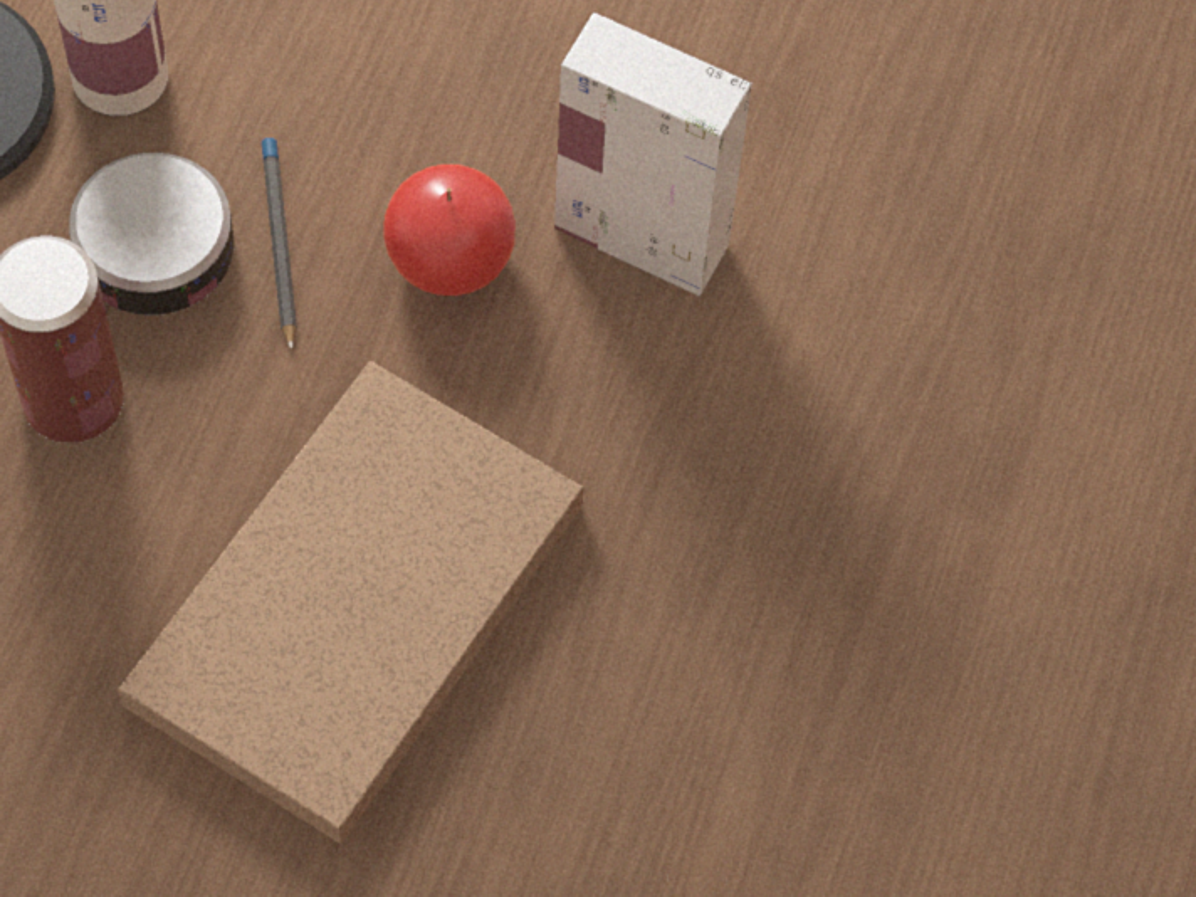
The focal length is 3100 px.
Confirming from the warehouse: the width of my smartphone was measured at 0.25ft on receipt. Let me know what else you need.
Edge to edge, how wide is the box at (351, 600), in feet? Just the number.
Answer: 0.4
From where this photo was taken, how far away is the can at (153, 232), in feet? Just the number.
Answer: 5.4
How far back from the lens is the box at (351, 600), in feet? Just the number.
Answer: 5.1
